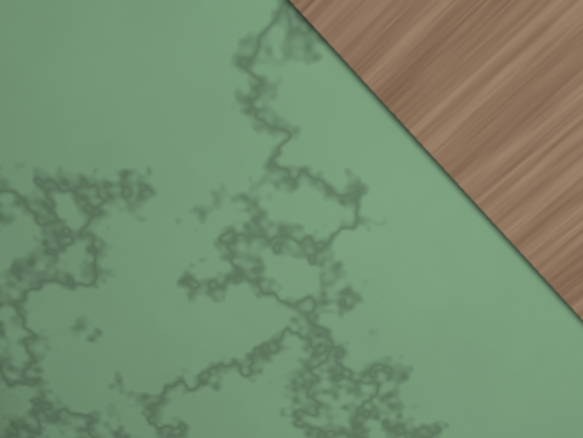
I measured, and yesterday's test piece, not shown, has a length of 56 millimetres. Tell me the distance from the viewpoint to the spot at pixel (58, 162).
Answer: Its depth is about 208 millimetres.
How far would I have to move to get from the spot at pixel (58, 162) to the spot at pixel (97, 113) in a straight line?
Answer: Looks like 22 millimetres.
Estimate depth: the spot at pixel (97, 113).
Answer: I'd estimate 203 millimetres.
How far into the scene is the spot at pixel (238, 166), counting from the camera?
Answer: Depth: 207 millimetres.
